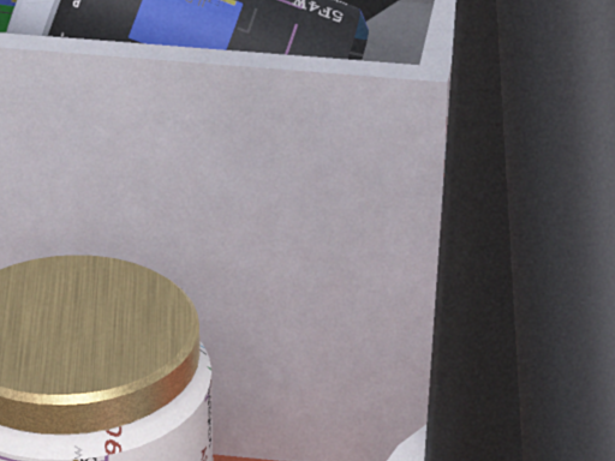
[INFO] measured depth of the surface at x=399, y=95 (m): 0.83
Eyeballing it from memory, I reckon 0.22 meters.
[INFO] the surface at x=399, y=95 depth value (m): 0.83
